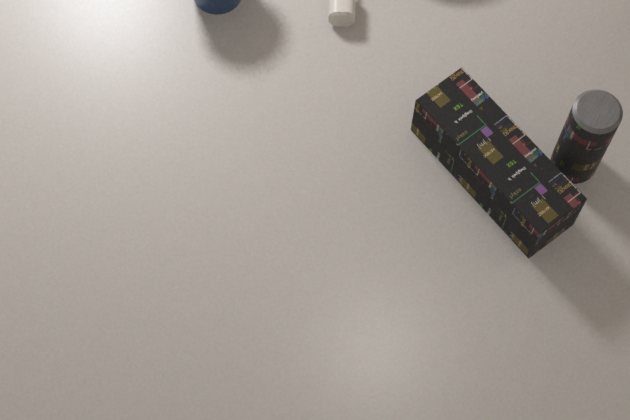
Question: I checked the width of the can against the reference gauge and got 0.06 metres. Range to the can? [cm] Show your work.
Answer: Actual size ≈ 6.0 cm (given)
Edges: (564, 124), (608, 146)
Size in the image = √((608 − 564)² + (146 − 124)²) = 49 px
Focal length ≈ 1230 px
Depth = focal length × actual size / size in the image = 1230 × 6.0 / 49 = 150.6 cm
